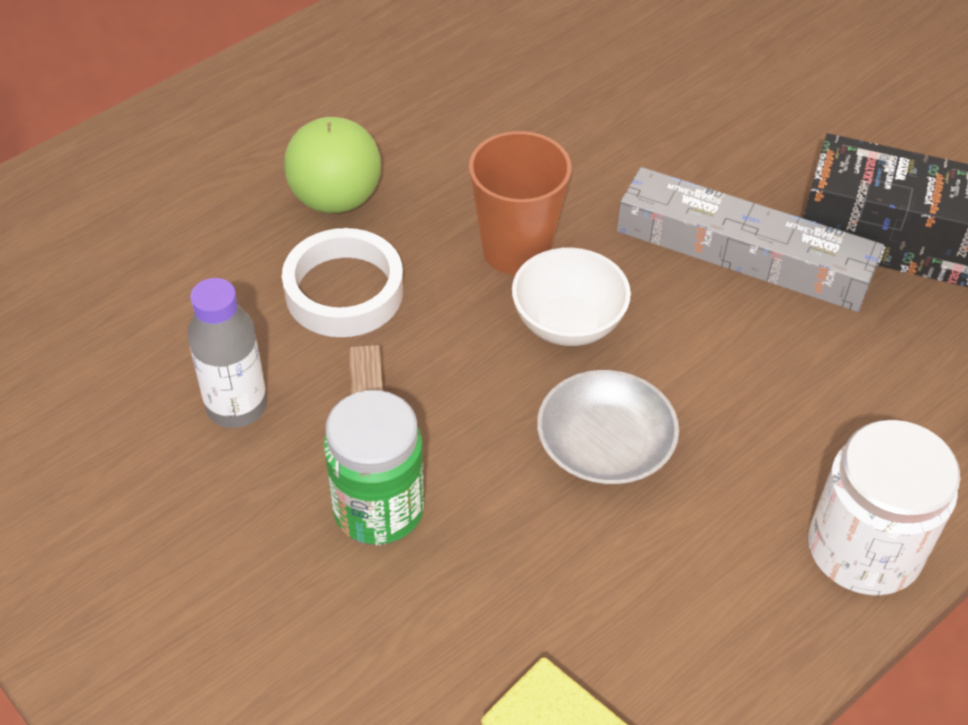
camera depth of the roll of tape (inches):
44.5
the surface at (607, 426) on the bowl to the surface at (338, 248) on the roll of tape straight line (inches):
10.8
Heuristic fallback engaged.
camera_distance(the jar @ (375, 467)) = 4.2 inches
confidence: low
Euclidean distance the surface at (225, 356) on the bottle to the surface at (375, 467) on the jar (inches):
5.9
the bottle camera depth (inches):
38.1
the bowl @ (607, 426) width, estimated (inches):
4
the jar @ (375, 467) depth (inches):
35.2
